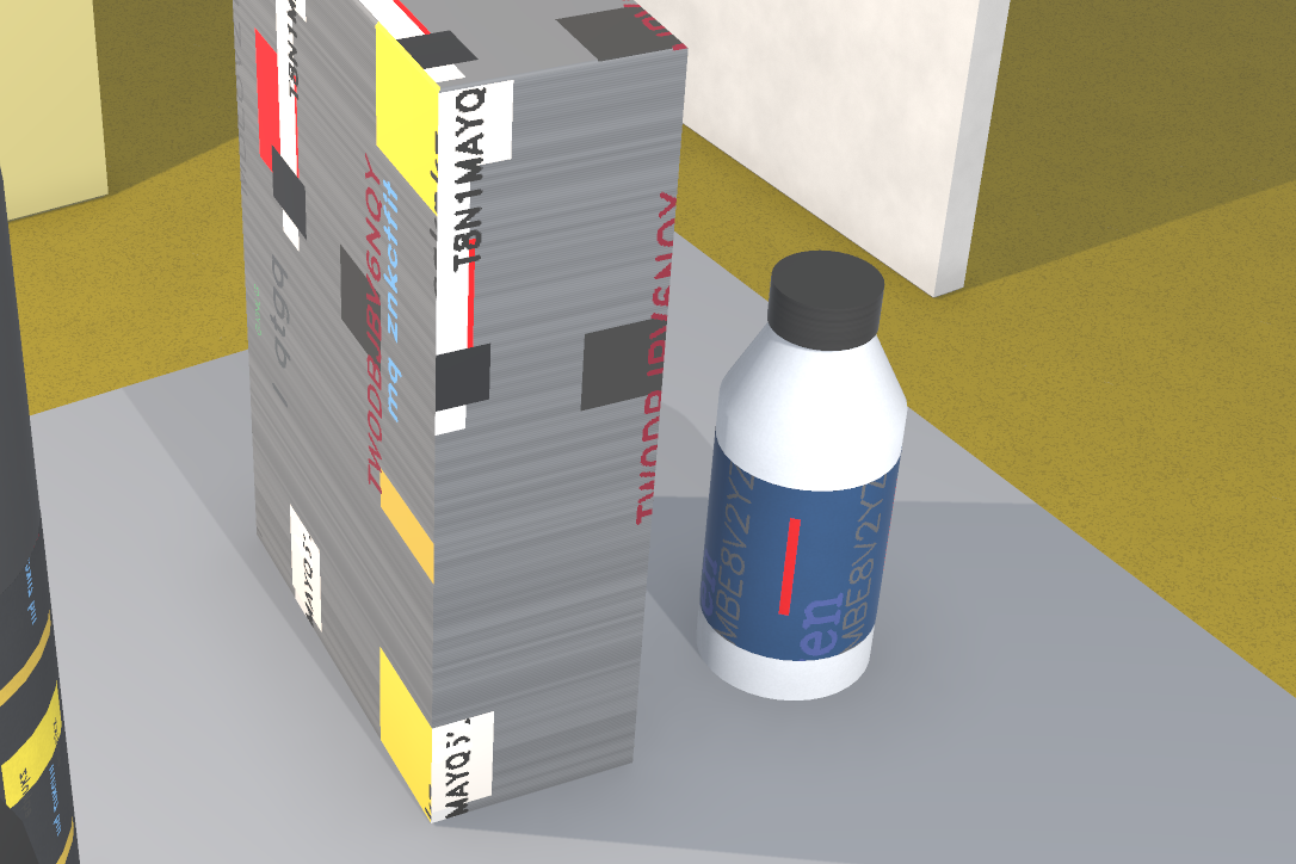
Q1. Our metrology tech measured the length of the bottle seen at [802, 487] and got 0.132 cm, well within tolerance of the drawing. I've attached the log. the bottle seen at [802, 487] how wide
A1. It's about 0.051 meters across.

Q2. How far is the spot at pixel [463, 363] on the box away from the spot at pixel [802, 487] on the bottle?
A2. Around 0.126 meters, point to point.

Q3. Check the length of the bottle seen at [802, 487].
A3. That 0.132 cm doesn't fit this picture. I'd estimate 0.132 meters.

